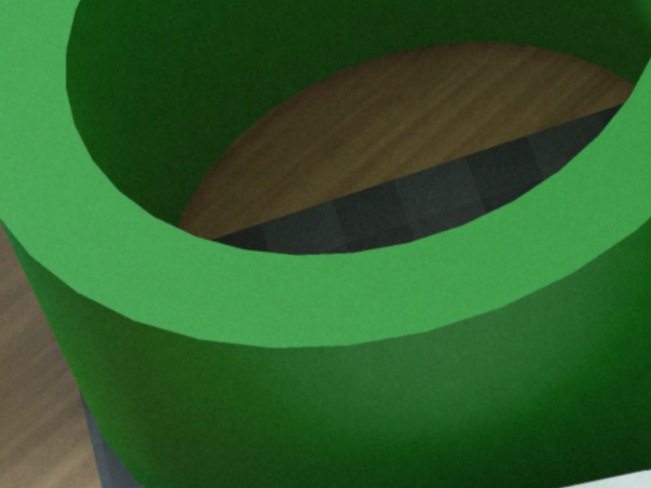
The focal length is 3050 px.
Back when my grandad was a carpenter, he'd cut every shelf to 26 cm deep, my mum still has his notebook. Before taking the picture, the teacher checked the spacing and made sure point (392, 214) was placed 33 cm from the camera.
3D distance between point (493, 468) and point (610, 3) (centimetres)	6.1
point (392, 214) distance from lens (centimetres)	33
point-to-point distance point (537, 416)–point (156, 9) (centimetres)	6.7
